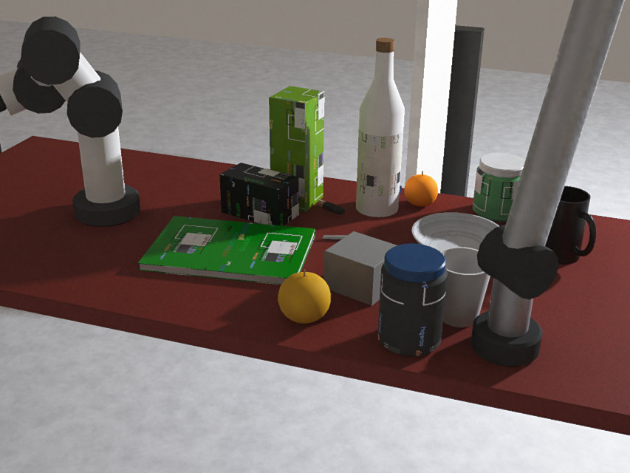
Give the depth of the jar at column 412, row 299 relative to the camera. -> 1 m
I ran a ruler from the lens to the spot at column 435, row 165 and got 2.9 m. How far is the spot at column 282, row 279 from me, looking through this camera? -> 1.274 m
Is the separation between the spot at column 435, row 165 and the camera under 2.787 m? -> Nope
